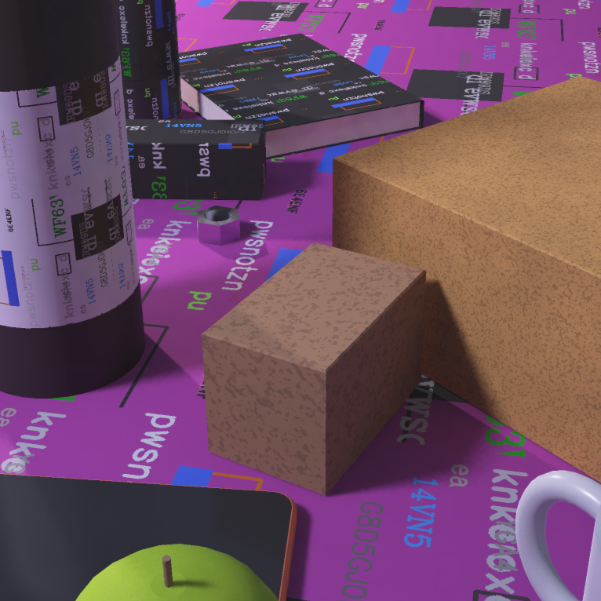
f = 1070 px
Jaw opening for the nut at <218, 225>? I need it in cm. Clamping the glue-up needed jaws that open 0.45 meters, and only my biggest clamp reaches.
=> Roughly 2.6 centimeters
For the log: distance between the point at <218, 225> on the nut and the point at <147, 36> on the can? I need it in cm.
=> Roughly 21.6 centimeters
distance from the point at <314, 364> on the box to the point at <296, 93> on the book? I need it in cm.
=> Roughly 44 centimeters
